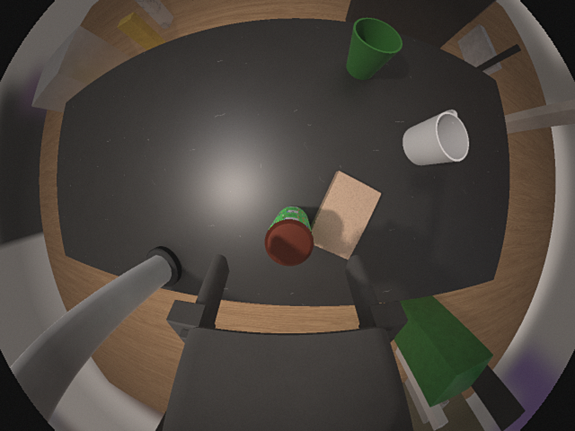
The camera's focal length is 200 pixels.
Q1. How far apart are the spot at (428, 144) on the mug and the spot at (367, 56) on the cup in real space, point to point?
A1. Approximately 6.3 in.

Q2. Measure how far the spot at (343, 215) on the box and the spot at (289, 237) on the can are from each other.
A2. Approximately 5.3 in.

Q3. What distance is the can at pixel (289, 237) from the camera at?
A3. Approximately 8 in.

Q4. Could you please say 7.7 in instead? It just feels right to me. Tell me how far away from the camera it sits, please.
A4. Approximately 8 in.

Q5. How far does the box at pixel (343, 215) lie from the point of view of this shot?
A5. Approximately 12 in.

